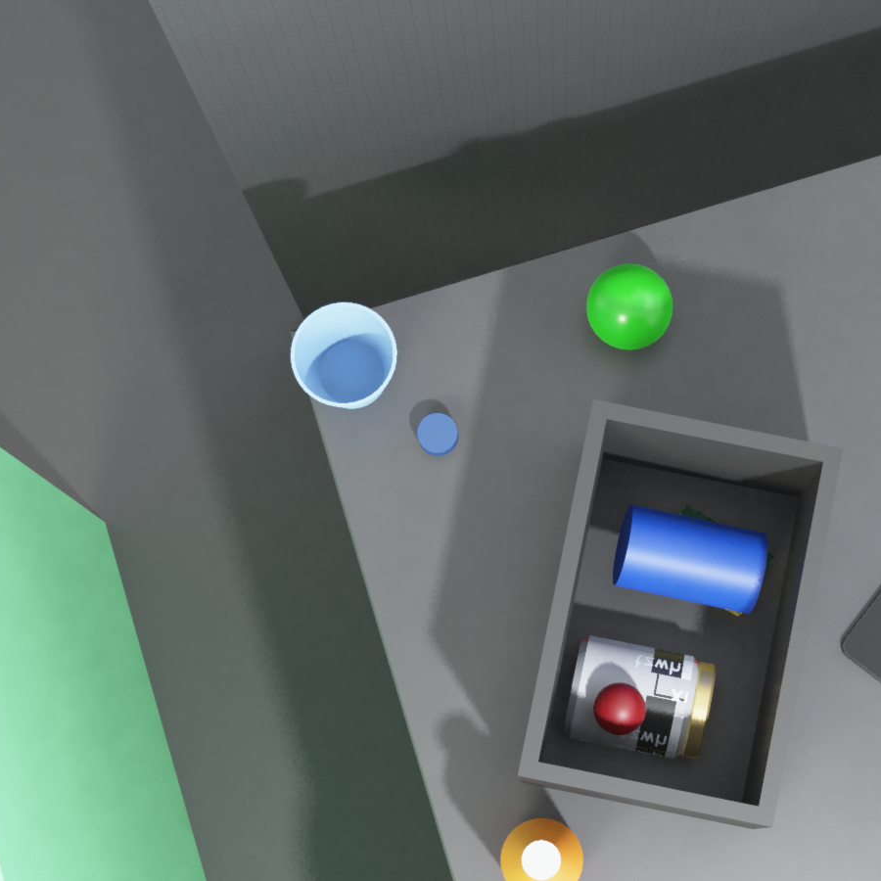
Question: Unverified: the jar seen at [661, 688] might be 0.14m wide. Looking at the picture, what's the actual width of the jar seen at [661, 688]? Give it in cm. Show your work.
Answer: Depth ~ 220.0 cm
Edge pixels: (573, 685), (708, 712)
Size in the image = sqrt((708 - 573)**2 + (712 - 685)**2) = 138 px
Focal length ~ 2670 px
Physical size = depth * size in the image / focal length = 220.0 * 138 / 2670 = 11.4 cm
